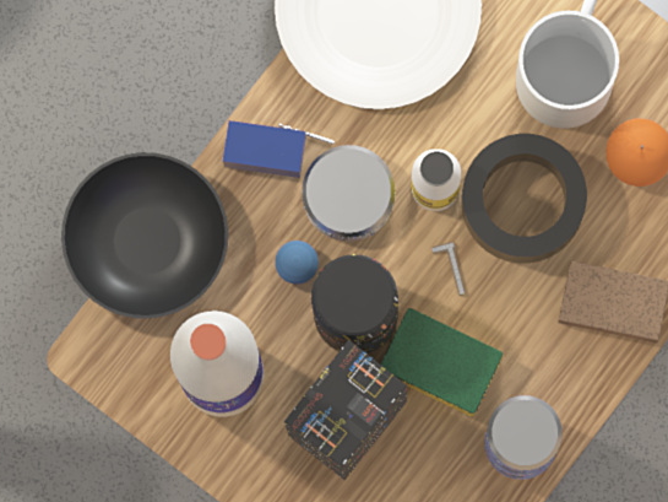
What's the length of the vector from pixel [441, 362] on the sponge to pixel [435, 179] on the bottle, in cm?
18
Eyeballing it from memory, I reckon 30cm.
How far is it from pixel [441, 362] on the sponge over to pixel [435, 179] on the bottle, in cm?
18
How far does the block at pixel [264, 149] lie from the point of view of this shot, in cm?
379
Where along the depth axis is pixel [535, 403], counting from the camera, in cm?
367
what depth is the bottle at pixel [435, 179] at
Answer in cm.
369
